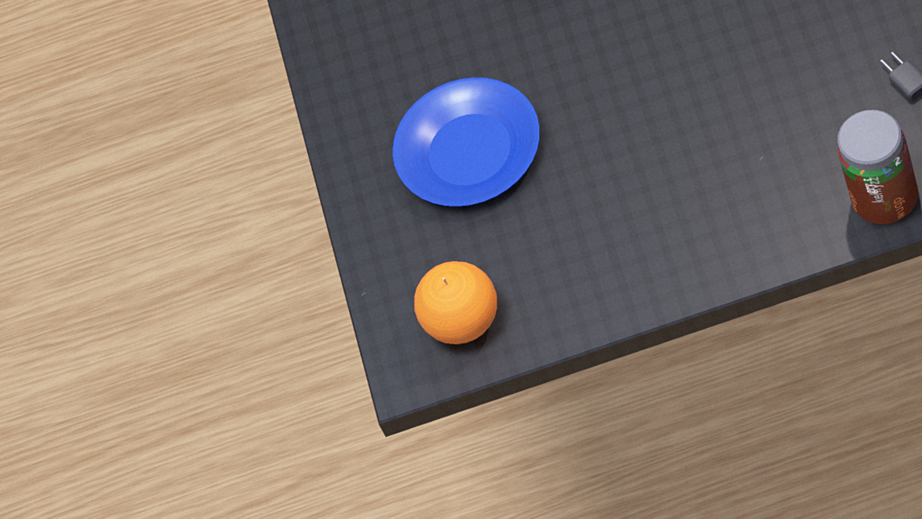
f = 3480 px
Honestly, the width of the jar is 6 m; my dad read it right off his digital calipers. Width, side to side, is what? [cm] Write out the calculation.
6 m can't be right, so I'll go by the picture.
Depth ≈ 315.2 cm
Edge pixels: (844, 175), (910, 158)
Size in pixels = √((910 − 844)² + (175 − 158)²) = 68 px
True size = depth × size in pixels / focal length = 315.2 × 68 / 3480 = 6.2 cm
